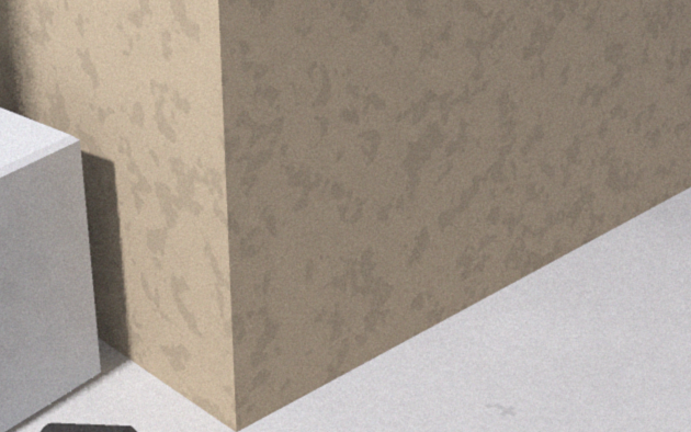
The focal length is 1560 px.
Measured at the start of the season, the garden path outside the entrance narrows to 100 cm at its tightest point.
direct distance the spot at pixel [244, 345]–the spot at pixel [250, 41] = 3.7 cm
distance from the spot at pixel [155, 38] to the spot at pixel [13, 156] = 2.1 cm
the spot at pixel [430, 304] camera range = 20.3 cm
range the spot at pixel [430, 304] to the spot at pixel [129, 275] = 3.9 cm
